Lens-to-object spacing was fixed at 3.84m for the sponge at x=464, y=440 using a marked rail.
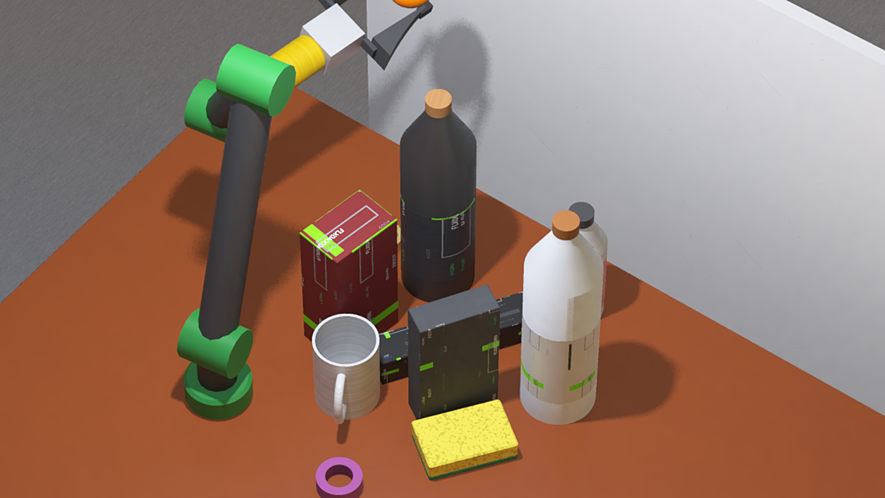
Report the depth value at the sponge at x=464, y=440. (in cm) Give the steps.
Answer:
Depth ≈ 384.0 cm (given)
Answer: 384.0 cm
